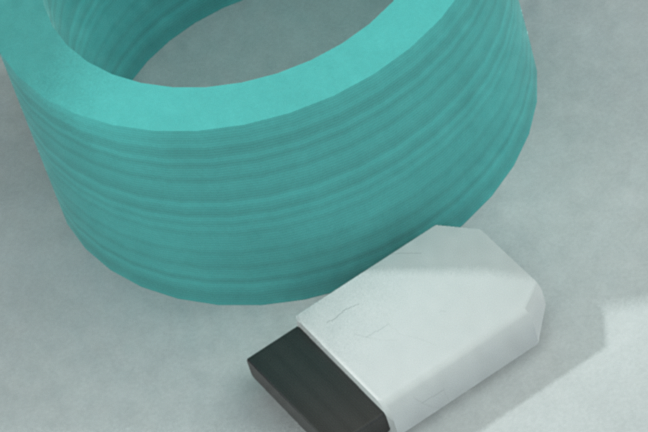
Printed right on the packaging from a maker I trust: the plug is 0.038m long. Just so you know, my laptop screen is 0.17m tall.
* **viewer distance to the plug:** 0.596m
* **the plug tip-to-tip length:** 0.038m
